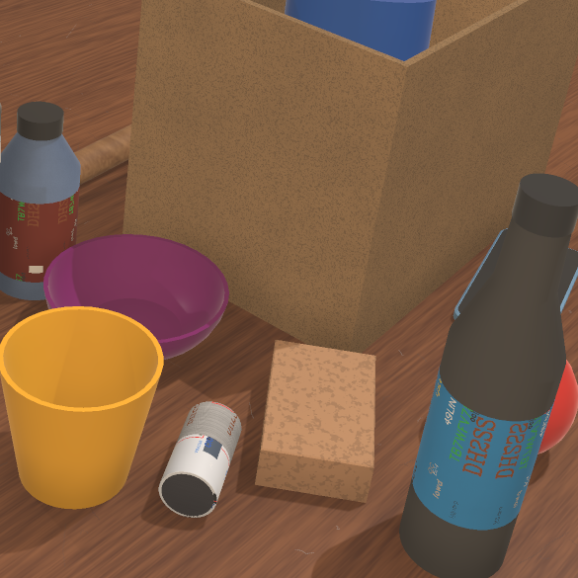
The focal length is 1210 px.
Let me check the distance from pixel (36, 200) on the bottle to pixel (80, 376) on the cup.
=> 5.3 in
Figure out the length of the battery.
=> 2.6 in
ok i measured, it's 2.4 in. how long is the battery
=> 2.4 in
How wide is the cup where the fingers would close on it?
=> 2.8 in
